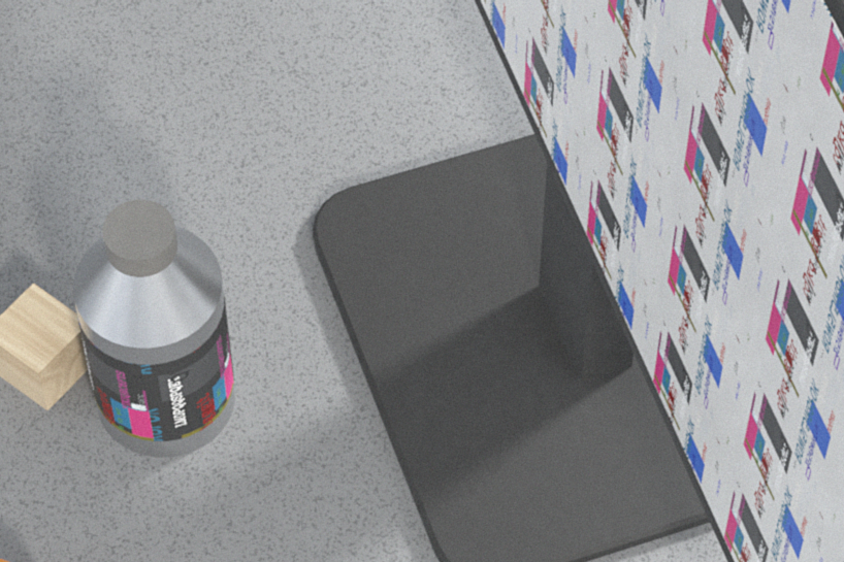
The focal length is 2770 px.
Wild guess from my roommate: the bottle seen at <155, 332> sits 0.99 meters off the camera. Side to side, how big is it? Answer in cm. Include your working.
Distance from the camera ≈ 118.4 cm
Endpoints: (83, 340), (226, 316)
Span in the image = √((226 − 83)² + (340 − 316)²) = 145 px
True span = distance from the camera × span in the image / focal length = 118.4 × 145 / 2770 = 6.2 cm
